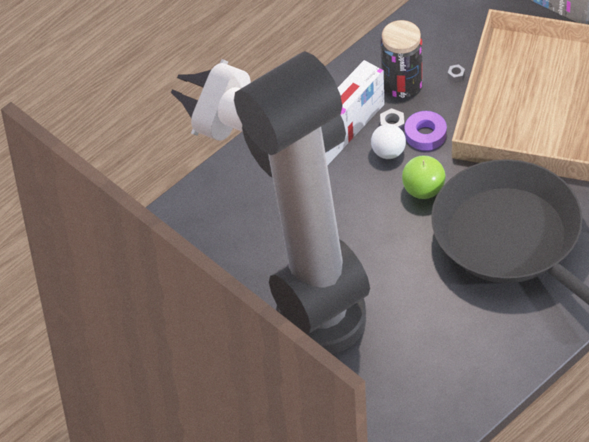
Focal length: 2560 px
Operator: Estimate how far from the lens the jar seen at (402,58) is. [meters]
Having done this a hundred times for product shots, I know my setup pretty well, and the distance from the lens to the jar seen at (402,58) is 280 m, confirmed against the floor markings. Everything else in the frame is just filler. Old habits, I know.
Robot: About 4.2 m, going by the photo. Is 280 m a typo?
